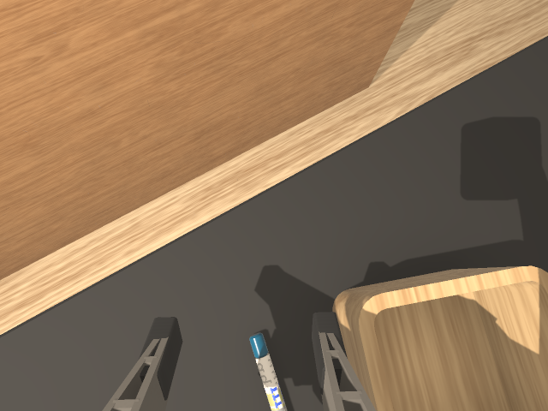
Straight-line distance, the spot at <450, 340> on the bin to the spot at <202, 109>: 59.6 cm.
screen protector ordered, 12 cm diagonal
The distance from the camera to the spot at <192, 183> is 92.9 cm.
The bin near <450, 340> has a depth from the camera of 17.5 cm.
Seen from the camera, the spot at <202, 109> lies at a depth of 64.1 cm.
